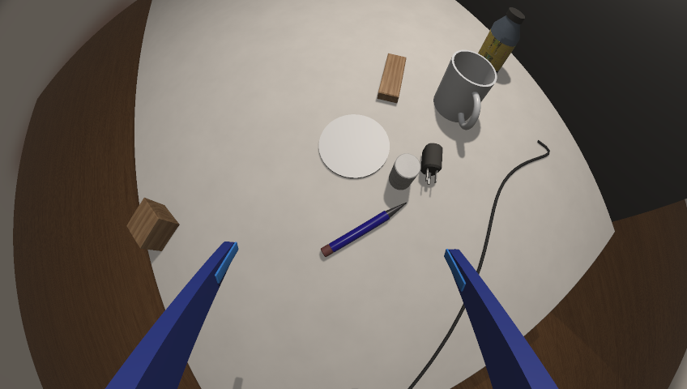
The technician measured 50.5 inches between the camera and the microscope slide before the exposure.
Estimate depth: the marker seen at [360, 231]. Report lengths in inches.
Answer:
~12 inches.
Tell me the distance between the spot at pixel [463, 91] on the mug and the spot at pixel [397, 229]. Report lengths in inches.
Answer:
~8.1 inches.
